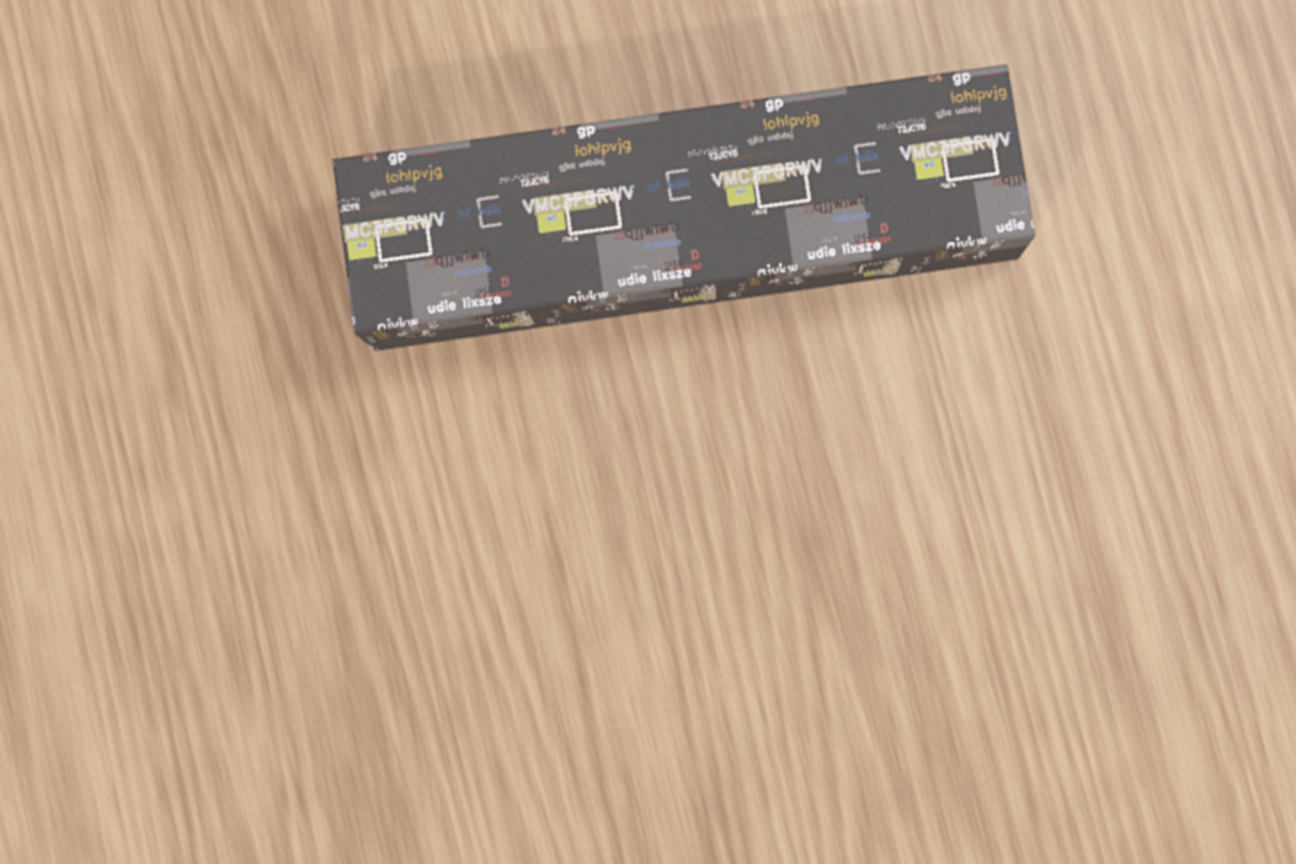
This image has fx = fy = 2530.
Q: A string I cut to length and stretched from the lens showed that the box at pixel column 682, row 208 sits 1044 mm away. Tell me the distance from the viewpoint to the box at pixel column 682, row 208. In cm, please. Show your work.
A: Depth ≈ 104.4 cm, as given
So the depth is 104.4 cm.
